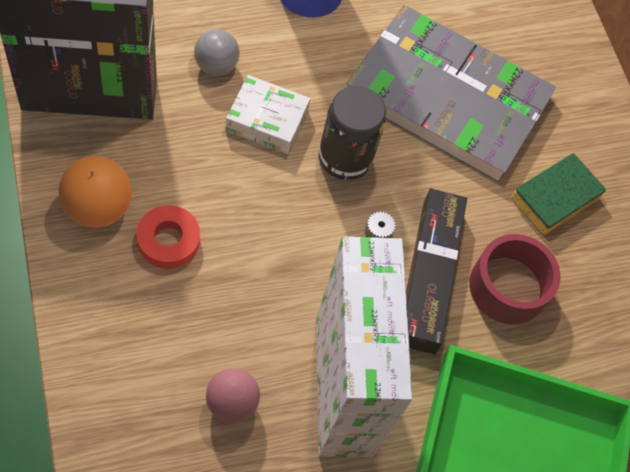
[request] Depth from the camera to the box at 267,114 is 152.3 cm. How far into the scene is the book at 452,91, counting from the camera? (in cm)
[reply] 158.7 cm
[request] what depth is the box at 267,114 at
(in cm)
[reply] 152.3 cm
